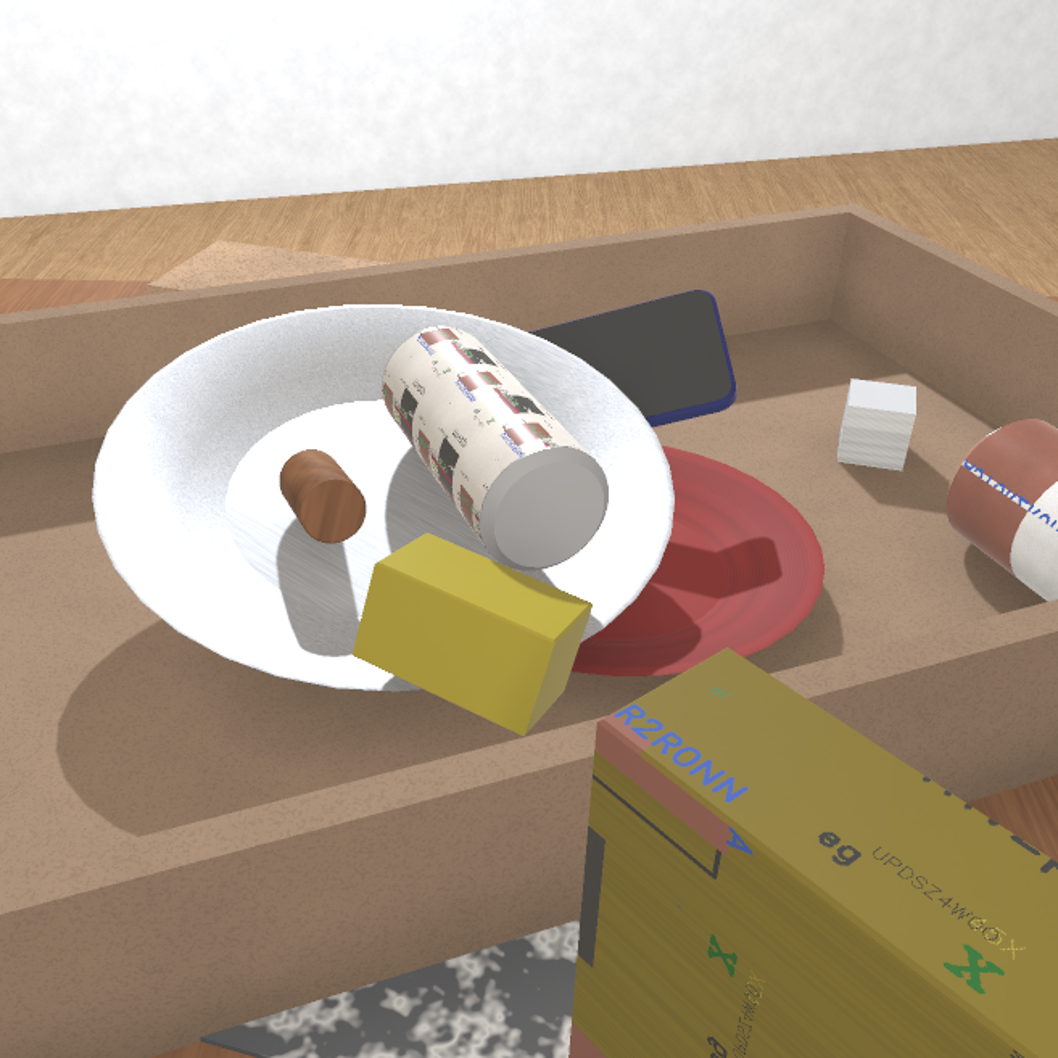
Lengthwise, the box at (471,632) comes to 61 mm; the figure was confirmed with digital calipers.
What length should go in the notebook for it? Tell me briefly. 61 mm end to end.
